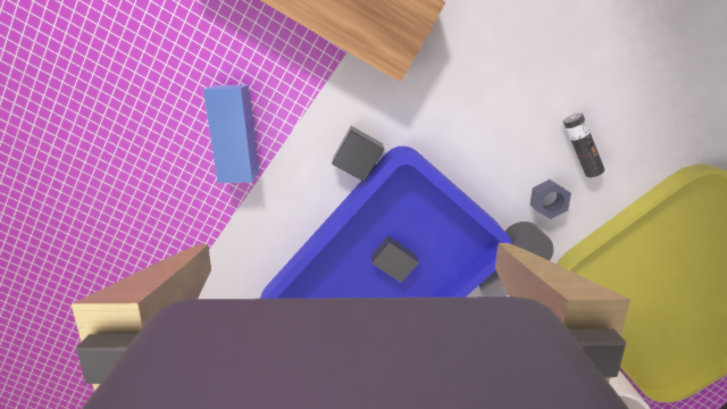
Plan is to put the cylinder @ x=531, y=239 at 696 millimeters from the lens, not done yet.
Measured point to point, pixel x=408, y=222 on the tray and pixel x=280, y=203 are 106 millimeters apart.
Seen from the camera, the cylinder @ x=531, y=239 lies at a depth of 339 millimeters.
